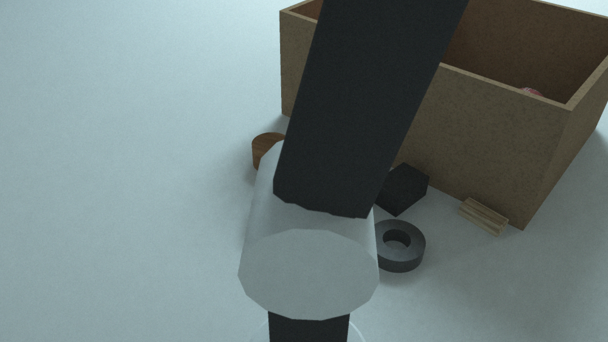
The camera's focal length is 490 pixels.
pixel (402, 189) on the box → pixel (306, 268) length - 34 cm
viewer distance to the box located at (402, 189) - 59.9 cm
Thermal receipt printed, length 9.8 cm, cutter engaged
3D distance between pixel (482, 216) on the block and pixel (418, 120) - 14.2 cm
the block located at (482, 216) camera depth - 58.3 cm
